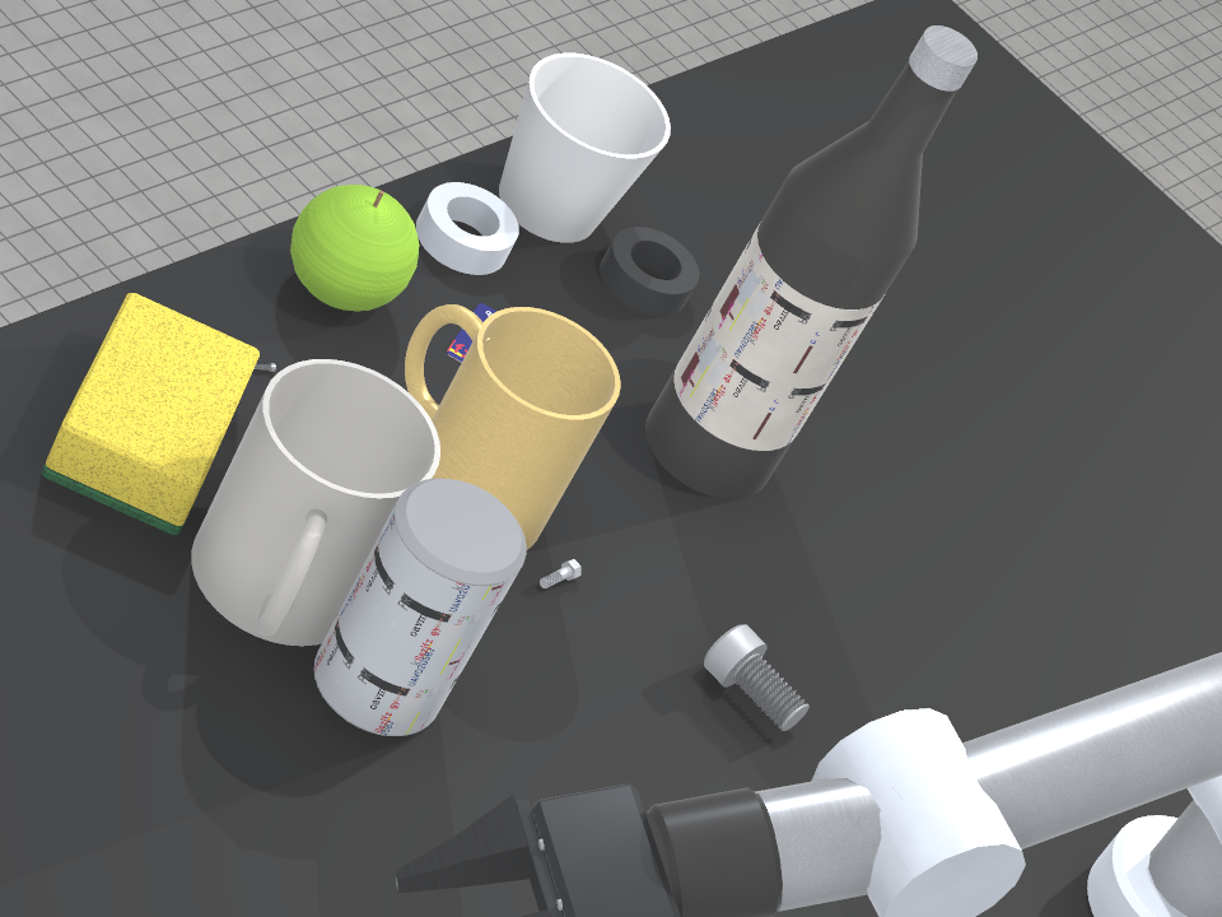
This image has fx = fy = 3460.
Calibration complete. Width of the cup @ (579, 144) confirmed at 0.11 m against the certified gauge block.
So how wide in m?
0.11
